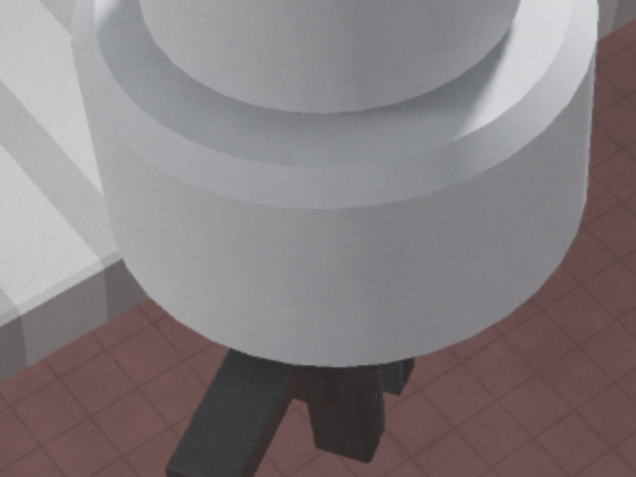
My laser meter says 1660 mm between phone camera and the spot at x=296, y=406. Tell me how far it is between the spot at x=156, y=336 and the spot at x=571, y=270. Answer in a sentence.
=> In the real scene, the spot at x=156, y=336 and the spot at x=571, y=270 are separated by 389 mm, point to point.
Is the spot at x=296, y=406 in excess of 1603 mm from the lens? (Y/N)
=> Y
